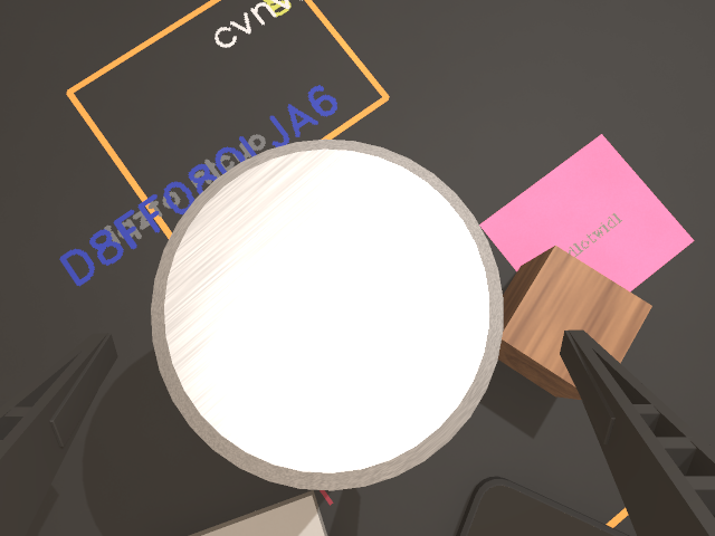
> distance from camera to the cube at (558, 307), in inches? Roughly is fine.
7
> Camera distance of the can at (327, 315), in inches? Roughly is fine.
4
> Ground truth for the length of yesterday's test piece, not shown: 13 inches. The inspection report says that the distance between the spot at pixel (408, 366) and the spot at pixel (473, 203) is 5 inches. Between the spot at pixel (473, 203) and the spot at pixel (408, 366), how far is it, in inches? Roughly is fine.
5
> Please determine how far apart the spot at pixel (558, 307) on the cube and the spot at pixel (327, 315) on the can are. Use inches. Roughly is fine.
4
